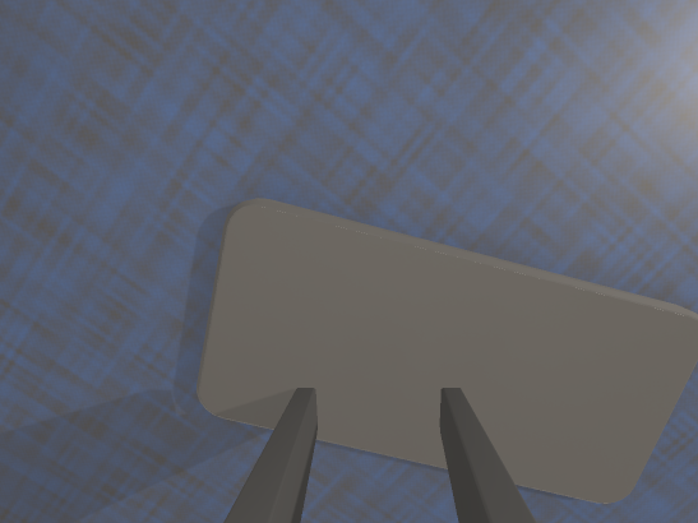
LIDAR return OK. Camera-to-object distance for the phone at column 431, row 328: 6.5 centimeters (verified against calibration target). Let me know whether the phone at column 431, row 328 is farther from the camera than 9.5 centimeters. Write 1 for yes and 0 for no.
0
